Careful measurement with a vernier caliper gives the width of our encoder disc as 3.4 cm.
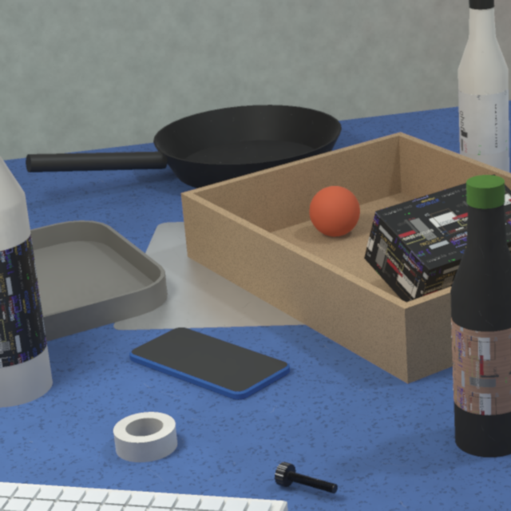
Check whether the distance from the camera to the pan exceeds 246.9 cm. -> Nope.
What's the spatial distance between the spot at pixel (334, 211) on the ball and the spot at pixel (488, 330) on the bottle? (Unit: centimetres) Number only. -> 49.5
